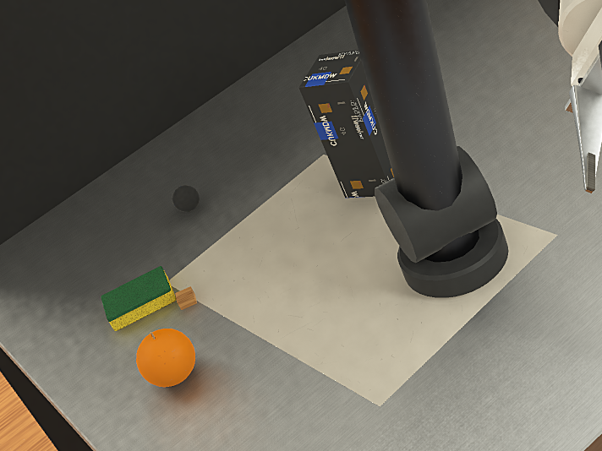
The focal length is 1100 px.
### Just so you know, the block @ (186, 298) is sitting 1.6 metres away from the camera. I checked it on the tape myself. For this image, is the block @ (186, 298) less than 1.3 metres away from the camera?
no

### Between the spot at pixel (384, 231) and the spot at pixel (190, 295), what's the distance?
0.29 metres

